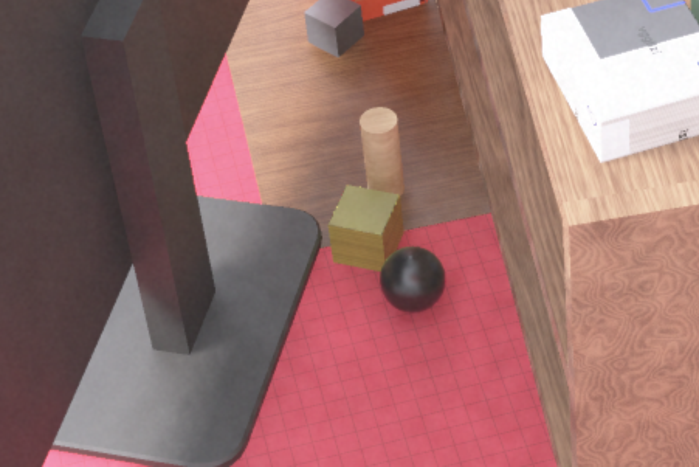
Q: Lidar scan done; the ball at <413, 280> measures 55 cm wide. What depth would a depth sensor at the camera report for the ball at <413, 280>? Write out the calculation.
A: 55 cm can't be right, so I'll go by the picture.
Actual span ≈ 4.1 cm
Edge pixels: (380, 280), (445, 280)
Span in the image = 445 − 380 = 65 px
Focal length ≈ 2300 px
Depth = focal length × actual span / span in the image = 2300 × 4.1 / 65 = 145.1 cm
